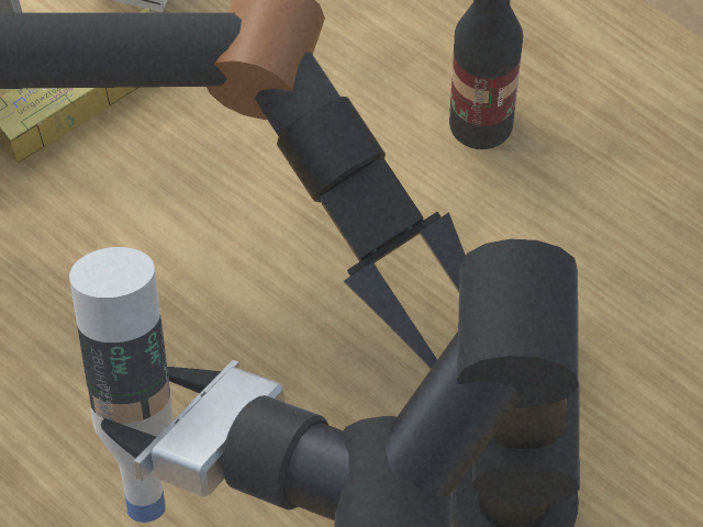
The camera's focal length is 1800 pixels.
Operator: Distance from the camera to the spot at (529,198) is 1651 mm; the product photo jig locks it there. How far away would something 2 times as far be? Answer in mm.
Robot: 3302 mm
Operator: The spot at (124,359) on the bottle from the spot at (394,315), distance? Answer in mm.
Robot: 259 mm
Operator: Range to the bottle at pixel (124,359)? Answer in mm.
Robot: 1280 mm
